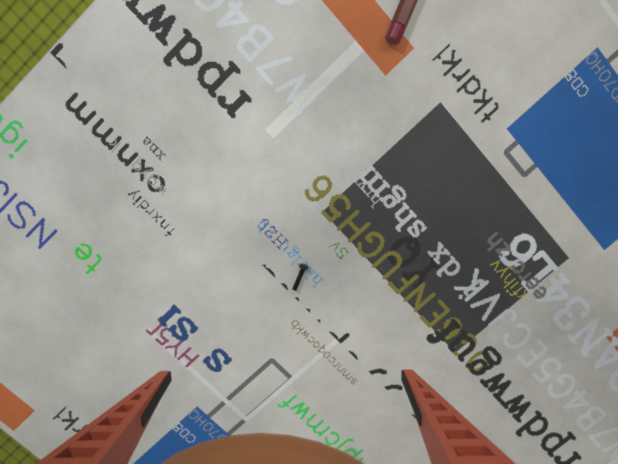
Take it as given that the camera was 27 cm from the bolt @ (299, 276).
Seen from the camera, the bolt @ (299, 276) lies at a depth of 27 cm.
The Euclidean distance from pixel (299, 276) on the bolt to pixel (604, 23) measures 25 cm.
